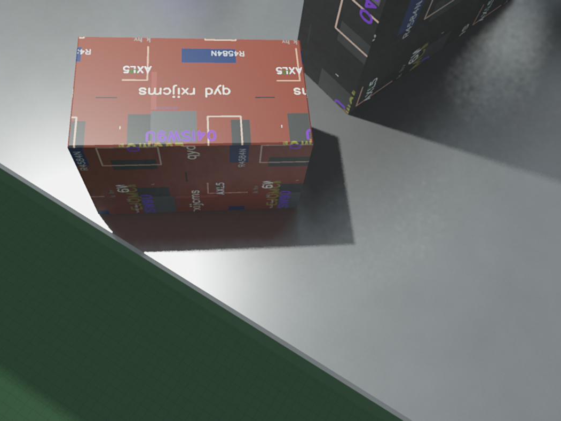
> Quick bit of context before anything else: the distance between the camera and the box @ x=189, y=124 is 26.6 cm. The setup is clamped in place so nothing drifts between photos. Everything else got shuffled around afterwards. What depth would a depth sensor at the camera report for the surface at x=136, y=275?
~122.4 cm
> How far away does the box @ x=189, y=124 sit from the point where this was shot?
26.6 cm
